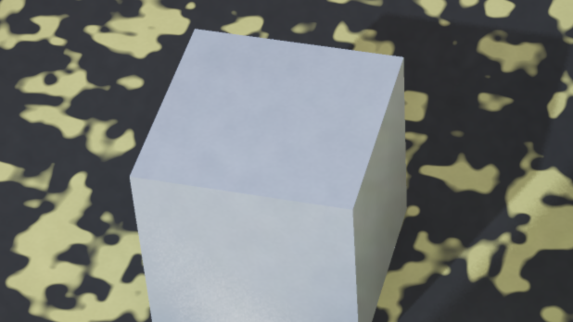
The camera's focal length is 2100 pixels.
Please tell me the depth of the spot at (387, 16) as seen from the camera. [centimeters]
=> 41.9 cm.
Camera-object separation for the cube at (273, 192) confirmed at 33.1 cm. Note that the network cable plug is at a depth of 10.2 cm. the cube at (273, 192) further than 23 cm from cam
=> yes
